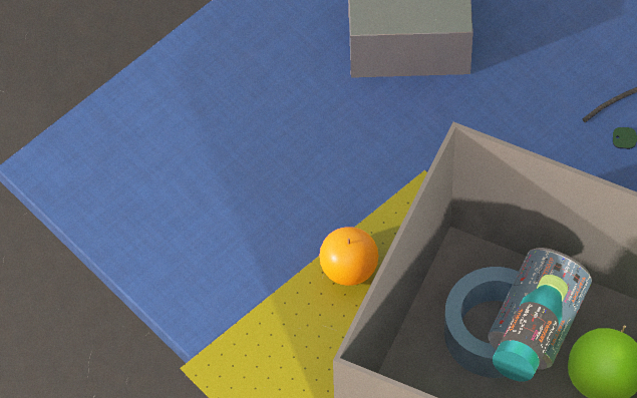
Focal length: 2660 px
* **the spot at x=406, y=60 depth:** 3.02m
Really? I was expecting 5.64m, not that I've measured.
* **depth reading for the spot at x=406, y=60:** 3.02m
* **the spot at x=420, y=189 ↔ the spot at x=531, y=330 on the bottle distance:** 0.18m
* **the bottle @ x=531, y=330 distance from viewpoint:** 2.69m
